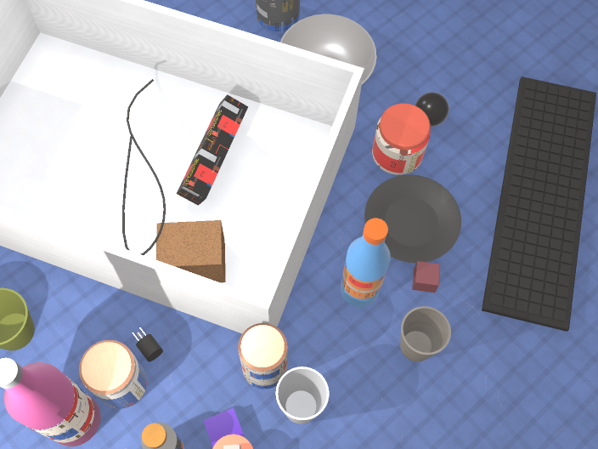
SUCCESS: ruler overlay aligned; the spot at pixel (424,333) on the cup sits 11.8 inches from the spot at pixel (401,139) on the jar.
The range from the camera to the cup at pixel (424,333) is 45.4 inches.
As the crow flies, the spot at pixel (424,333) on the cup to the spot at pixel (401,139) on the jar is 11.8 inches.
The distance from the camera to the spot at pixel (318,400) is 42.9 inches.
